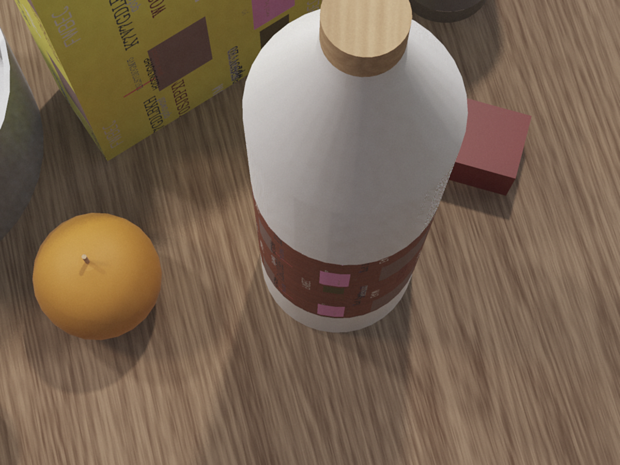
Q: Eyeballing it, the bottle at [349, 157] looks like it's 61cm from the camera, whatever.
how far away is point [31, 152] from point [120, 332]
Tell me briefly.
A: In the real scene, point [120, 332] and point [31, 152] are separated by 11.9cm, point to point.
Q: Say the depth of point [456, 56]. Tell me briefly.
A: The camera is separated from point [456, 56] by 71.4cm.
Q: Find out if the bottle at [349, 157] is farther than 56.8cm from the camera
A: no
